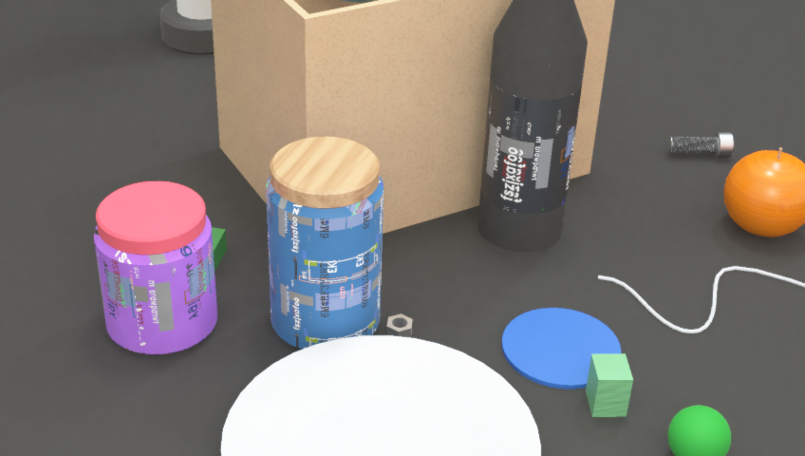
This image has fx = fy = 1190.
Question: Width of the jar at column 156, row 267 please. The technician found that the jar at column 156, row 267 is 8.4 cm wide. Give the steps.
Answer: True span = 8.4 cm, as given
There's nothing to calculate: the width is 8.4 cm.
